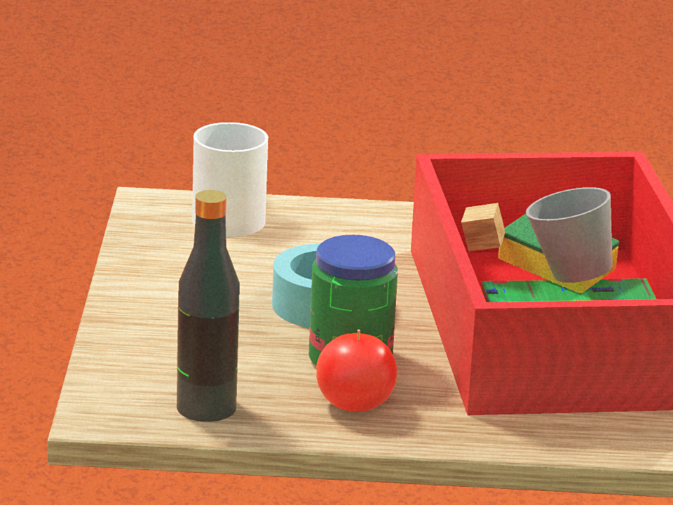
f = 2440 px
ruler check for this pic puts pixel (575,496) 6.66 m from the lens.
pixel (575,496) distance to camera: 6.66 m
